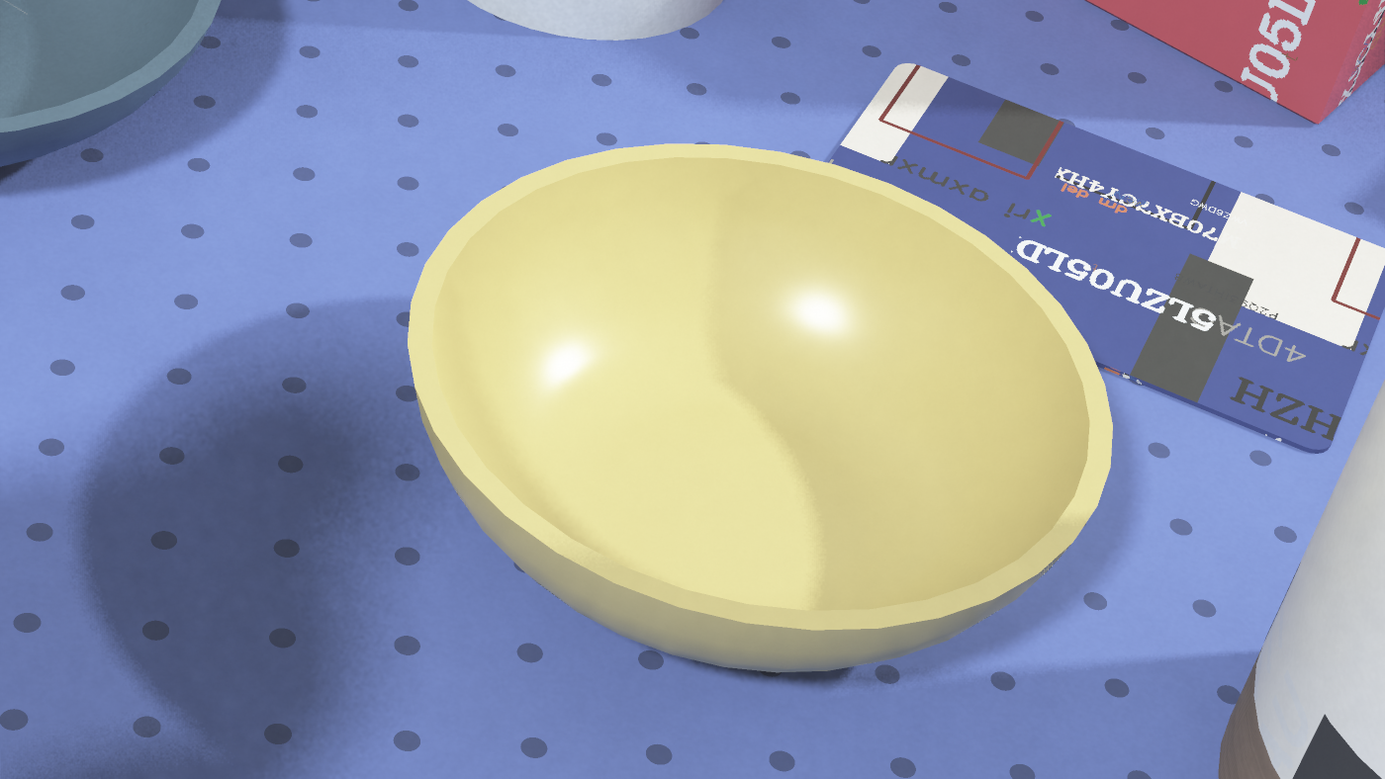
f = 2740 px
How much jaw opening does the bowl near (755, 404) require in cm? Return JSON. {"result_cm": 8.8}
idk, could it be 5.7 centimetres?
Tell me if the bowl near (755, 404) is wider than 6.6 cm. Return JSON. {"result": true}
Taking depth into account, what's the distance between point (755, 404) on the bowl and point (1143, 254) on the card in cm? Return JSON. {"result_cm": 7.9}
